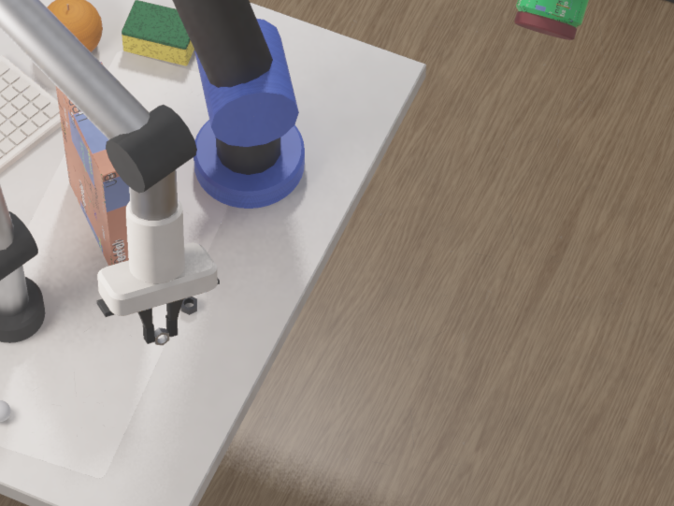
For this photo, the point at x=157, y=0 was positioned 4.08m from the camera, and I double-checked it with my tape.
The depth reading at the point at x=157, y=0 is 4.08m.
